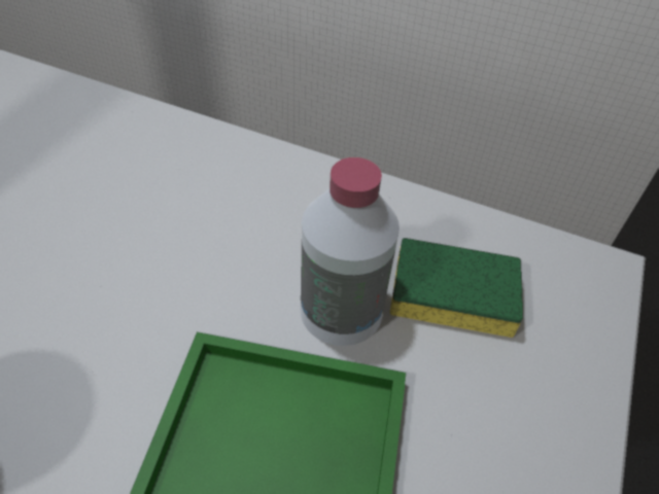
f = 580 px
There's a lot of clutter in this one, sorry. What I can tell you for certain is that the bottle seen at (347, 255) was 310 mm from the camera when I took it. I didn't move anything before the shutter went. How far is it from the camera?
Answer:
That's given as 310 mm.
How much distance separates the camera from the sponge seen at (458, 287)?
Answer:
Depth: 381 mm.
